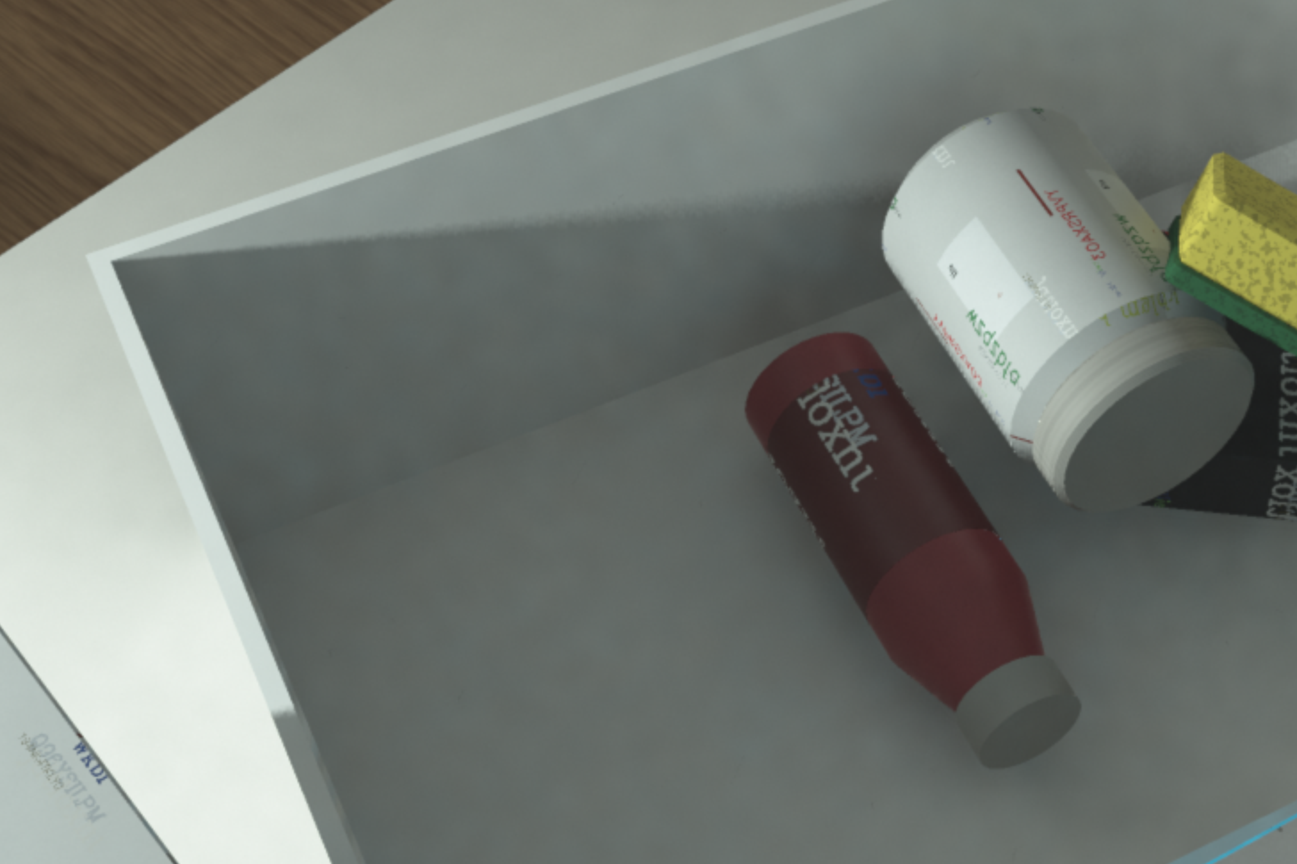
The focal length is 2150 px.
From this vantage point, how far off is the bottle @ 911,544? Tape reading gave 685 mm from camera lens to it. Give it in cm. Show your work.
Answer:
Depth = 68.5 cm (from the question)
Answer: 68.5 cm
